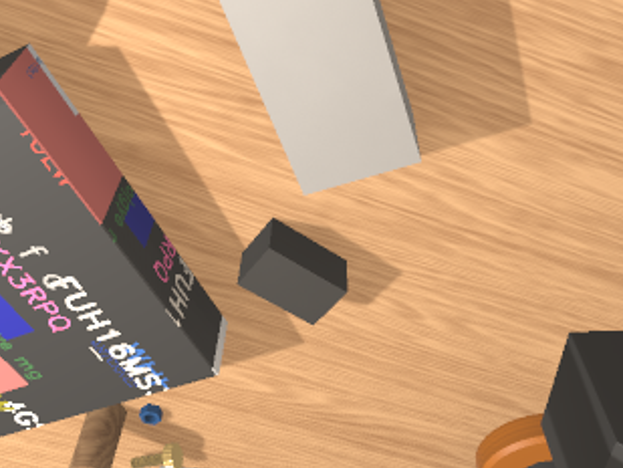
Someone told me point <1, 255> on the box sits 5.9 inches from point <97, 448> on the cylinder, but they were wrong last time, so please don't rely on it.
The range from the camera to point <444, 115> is 13 inches.
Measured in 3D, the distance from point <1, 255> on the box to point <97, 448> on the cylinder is 6.2 inches.
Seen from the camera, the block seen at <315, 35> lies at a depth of 10.4 inches.
